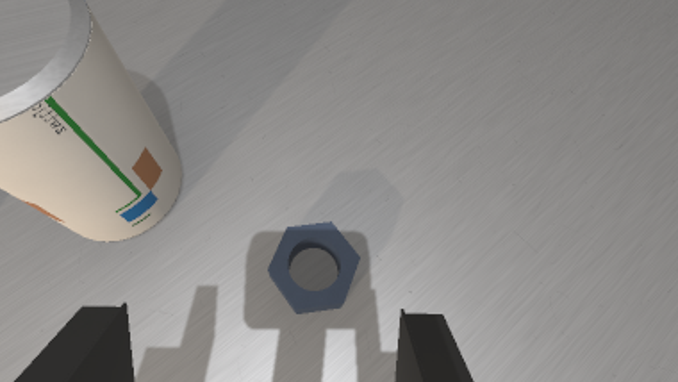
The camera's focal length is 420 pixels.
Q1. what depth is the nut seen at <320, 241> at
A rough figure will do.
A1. It's about 21 centimeters away.

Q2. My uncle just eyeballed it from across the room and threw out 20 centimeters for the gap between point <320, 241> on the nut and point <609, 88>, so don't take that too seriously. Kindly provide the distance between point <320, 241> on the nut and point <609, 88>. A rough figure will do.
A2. Straight line: 22 centimeters.

